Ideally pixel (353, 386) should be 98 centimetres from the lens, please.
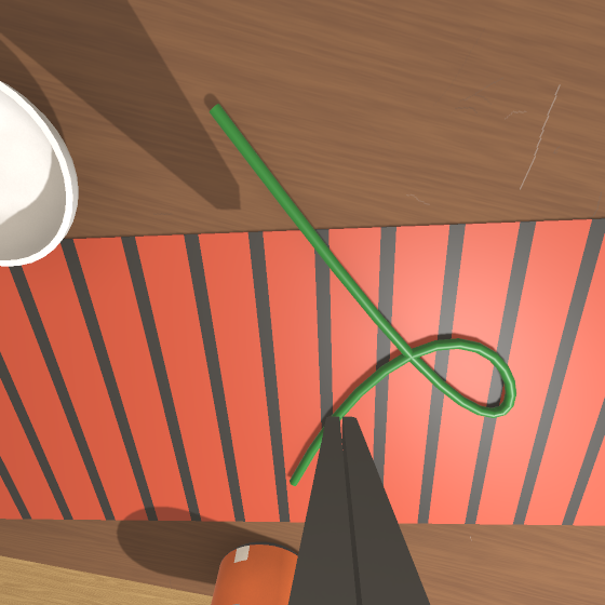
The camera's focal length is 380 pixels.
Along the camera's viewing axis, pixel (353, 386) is 24 centimetres out.
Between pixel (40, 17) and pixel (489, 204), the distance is 22 centimetres.
